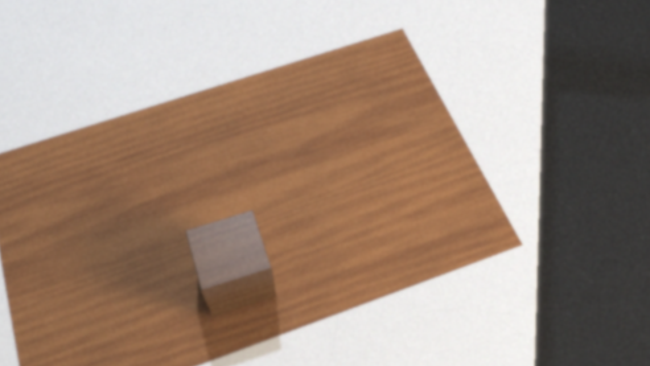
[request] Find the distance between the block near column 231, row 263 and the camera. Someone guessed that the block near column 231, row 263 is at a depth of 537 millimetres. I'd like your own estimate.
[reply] 417 millimetres
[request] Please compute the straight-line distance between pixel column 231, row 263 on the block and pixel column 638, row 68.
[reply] 1189 millimetres
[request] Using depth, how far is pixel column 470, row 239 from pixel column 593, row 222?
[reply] 811 millimetres
